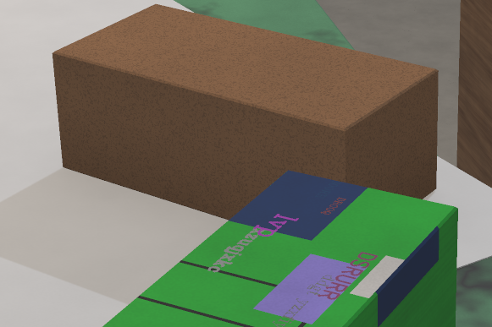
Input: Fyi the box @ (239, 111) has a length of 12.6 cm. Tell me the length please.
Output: 12.6 cm
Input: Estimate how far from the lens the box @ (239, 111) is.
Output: 47 cm
